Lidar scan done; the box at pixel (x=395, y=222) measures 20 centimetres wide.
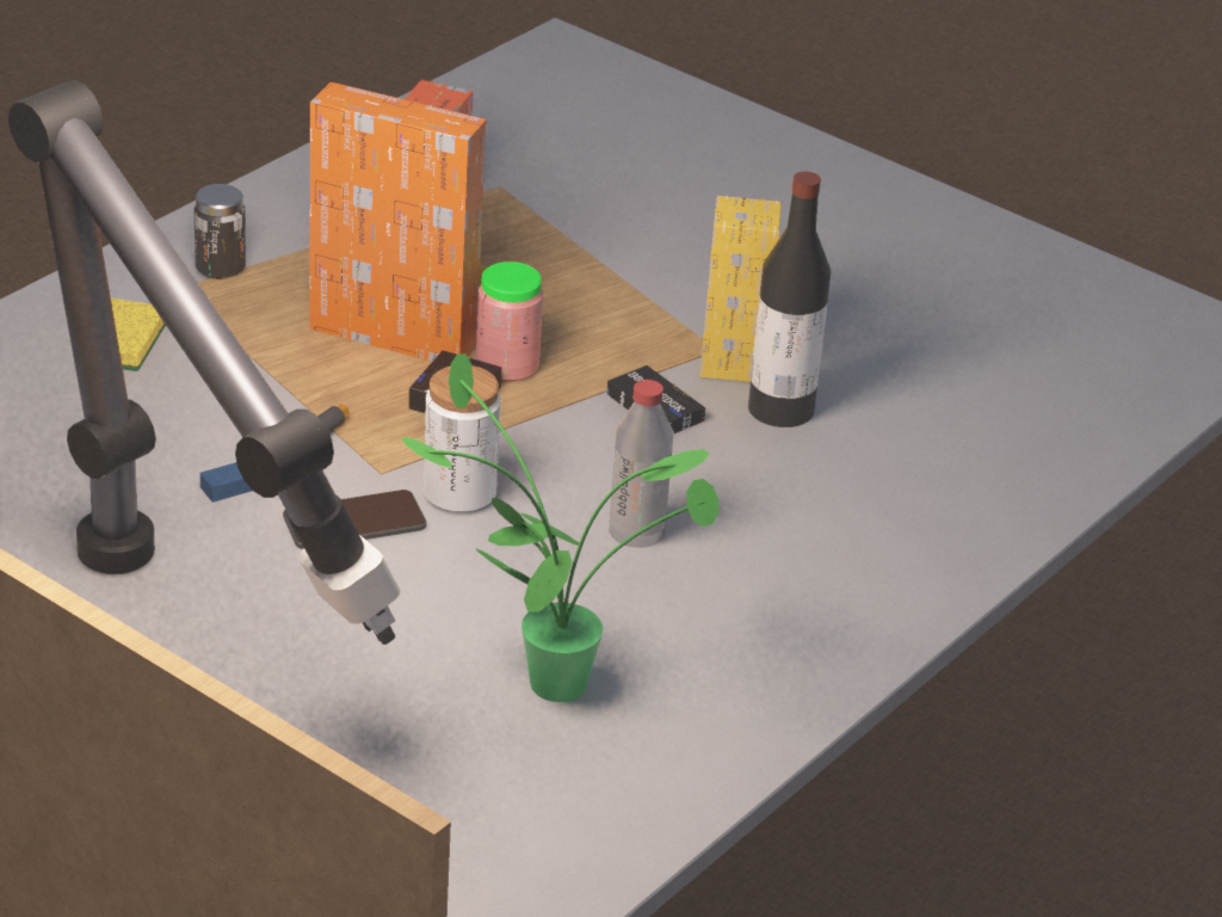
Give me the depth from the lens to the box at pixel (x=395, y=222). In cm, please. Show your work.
Physical size = 20.0 cm, as given
Edge pixels: (310, 219), (481, 226)
Apparent size = √((481 - 310)² + (226 - 219)²) = 171 px
Focal length ≈ 3020 px
Depth = focal length × physical size / apparent size = 3020 × 20.0 / 171 = 353.2 cm
